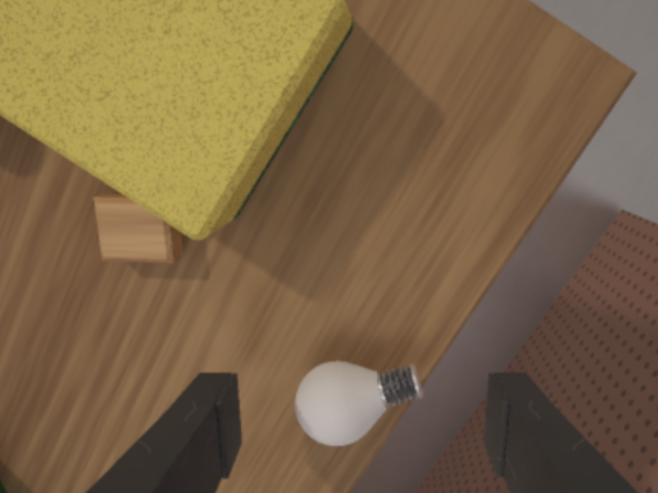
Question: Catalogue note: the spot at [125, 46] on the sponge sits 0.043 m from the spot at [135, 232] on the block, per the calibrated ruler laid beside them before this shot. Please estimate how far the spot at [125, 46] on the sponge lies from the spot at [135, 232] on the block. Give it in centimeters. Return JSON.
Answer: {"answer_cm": 4.3}

